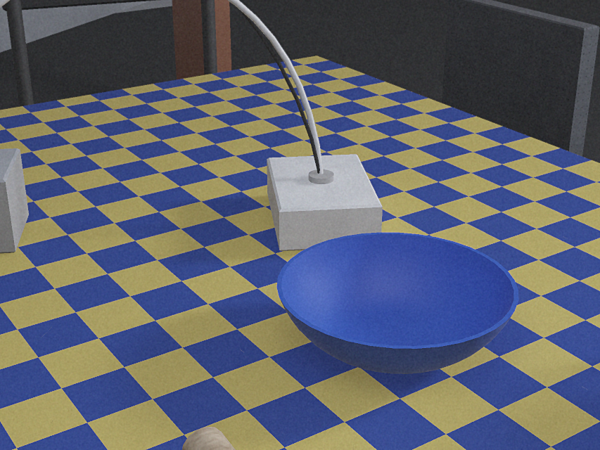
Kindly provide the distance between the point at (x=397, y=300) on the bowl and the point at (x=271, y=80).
approx. 0.589 metres
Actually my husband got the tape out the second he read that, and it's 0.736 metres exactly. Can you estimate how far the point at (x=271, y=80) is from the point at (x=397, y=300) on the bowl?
0.736 metres
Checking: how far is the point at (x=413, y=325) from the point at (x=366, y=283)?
approx. 0.063 metres
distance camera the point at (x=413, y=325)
approx. 0.797 metres
